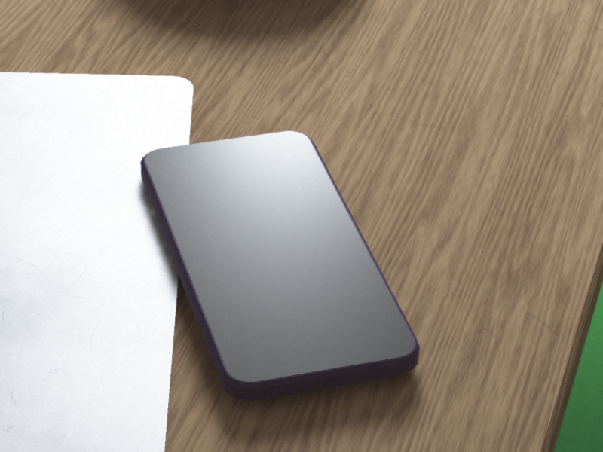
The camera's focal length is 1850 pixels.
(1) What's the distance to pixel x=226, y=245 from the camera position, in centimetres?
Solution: ~70.3 centimeters
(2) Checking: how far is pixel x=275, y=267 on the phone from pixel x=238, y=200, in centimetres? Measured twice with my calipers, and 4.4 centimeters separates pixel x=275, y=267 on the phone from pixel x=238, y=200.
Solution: 4.4 centimeters
